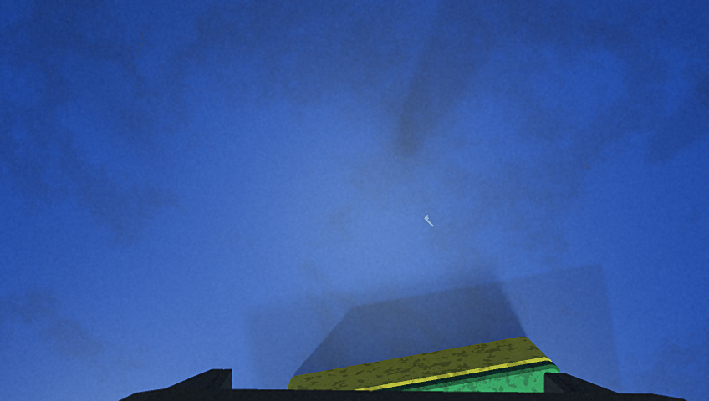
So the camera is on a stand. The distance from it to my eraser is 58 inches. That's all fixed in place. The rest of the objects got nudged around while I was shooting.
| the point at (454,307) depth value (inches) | 8 |
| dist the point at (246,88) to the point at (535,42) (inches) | 5 |
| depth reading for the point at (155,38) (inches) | 8 |
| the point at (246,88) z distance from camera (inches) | 8 |
